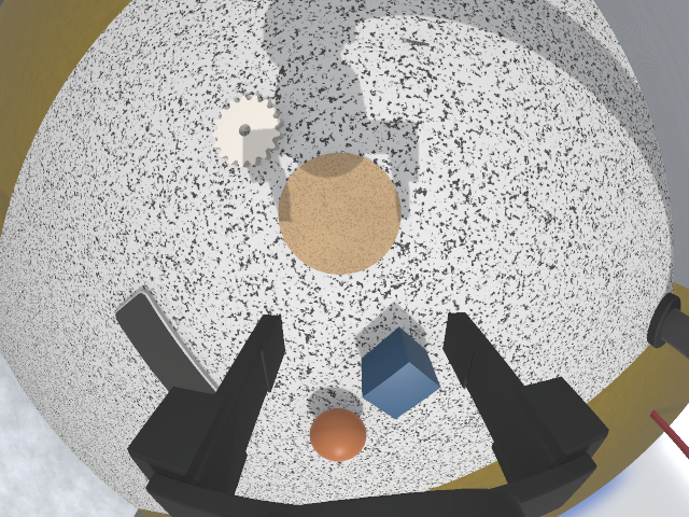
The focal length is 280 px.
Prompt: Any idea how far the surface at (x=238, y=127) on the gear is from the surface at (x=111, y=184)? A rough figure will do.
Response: 16 centimetres

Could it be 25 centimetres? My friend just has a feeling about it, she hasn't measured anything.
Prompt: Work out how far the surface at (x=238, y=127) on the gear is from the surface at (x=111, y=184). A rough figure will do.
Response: 16 centimetres

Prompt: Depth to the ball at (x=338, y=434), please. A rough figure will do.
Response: 22 centimetres

